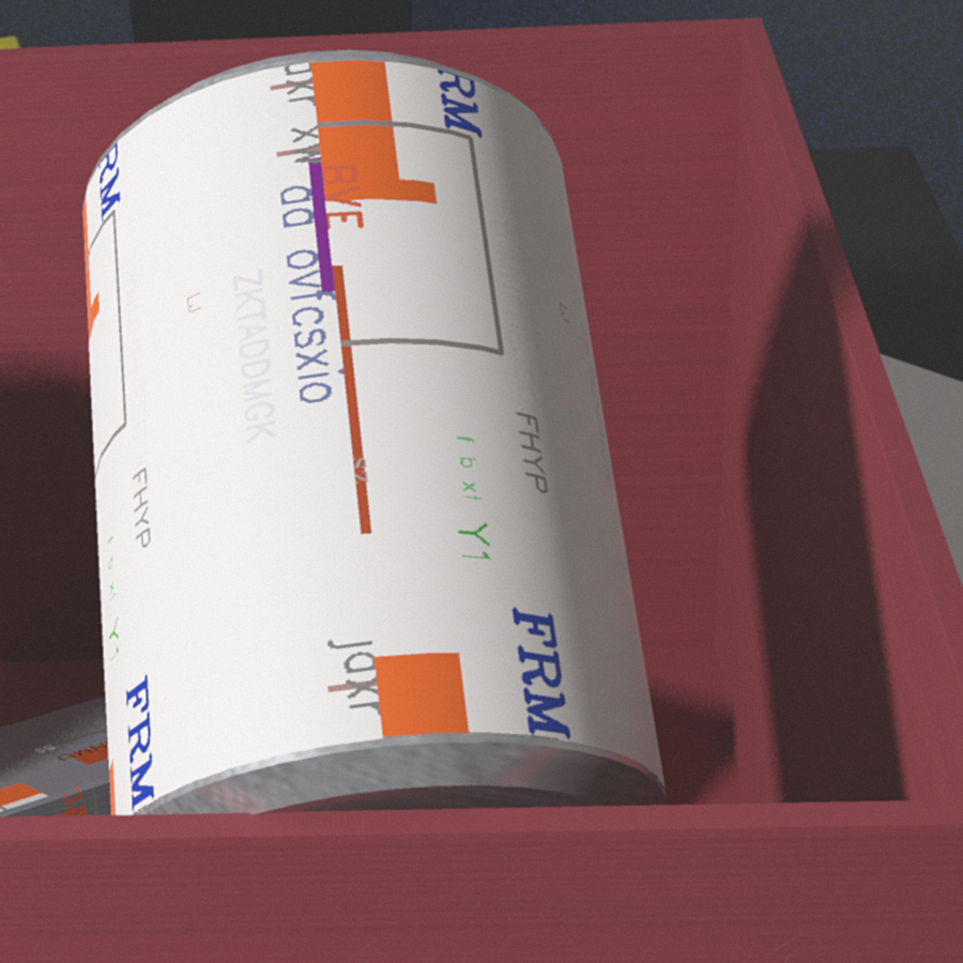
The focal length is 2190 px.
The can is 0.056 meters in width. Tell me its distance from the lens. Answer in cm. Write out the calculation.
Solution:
Real span ~ 5.6 cm (given)
Edges: (95, 447), (603, 423)
Span in the image = sqrt((603 - 95)**2 + (447 - 423)**2) = 509 px
Distance from the camera = focal length * real span / span in the image = 2190 * 5.6 / 509 = 24.1 cm
